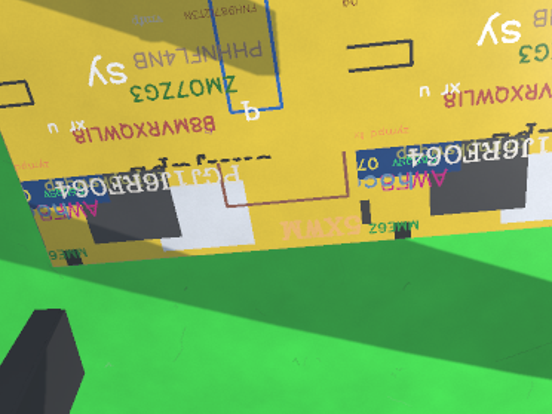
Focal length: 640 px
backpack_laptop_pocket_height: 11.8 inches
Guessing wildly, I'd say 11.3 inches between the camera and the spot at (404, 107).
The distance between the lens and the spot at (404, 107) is 8.3 inches.
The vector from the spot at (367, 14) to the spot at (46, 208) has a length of 5.4 inches.
